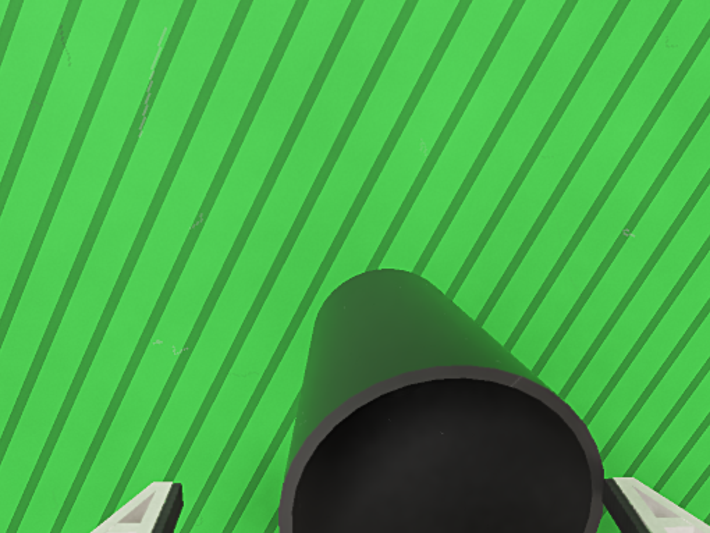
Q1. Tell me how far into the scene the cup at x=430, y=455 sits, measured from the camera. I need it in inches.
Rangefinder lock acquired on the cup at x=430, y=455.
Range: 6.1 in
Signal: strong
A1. 6.1

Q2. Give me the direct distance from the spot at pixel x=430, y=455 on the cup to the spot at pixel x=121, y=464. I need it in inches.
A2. 3.4

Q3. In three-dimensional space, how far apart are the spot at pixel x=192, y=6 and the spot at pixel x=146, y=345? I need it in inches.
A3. 3.3

